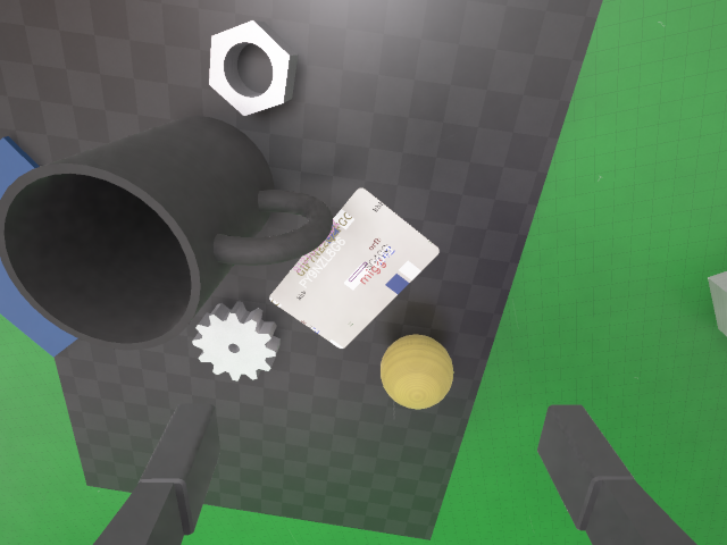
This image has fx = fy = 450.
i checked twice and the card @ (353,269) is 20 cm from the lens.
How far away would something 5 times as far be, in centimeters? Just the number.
100

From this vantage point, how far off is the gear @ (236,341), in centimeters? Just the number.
21.2

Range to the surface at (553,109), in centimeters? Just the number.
16.3

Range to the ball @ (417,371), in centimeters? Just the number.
18.7

